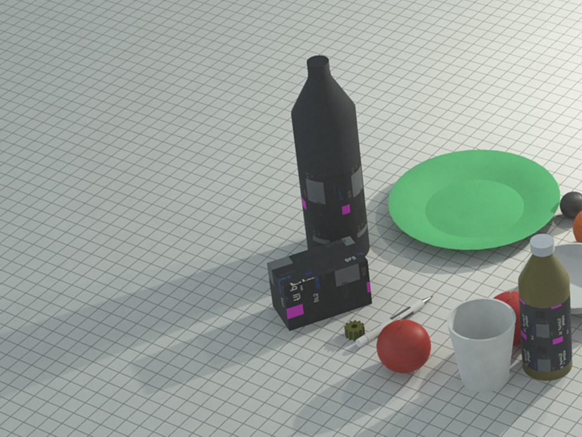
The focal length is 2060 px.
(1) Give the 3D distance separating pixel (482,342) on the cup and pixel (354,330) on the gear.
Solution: roughly 0.8 feet
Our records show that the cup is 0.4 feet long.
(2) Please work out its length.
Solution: 0.4 feet
